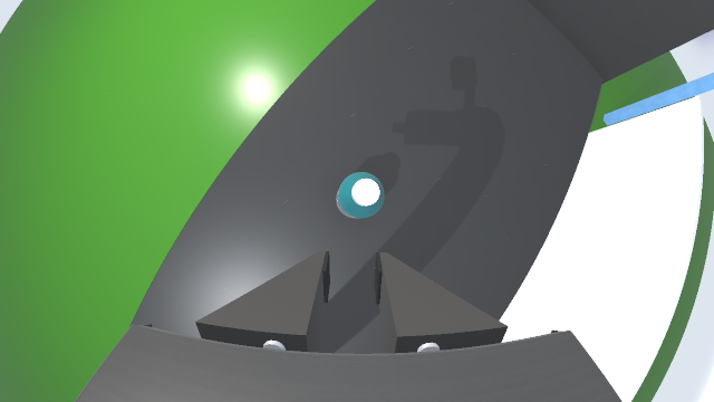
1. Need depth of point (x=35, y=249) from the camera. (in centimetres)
109.4 centimeters
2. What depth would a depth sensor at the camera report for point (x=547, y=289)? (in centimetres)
57.9 centimeters
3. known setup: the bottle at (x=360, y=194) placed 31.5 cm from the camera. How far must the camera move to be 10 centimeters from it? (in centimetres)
21.5 centimeters
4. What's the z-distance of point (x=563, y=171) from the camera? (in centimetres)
49.1 centimeters
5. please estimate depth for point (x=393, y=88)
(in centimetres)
45.8 centimeters
